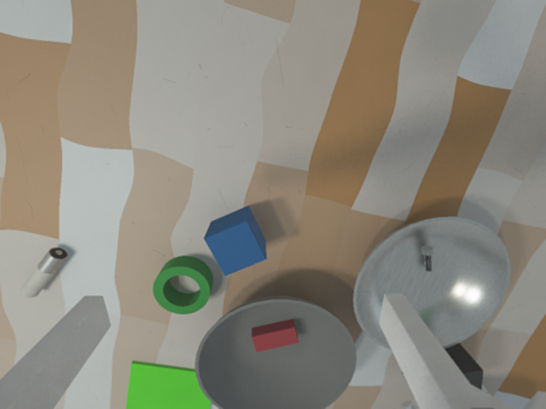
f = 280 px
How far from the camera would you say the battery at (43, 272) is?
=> 23.5 cm
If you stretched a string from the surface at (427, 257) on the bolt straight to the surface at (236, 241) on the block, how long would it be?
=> 17.6 cm
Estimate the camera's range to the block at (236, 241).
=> 21.1 cm
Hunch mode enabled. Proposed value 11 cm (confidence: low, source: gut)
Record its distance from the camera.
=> 21.1 cm
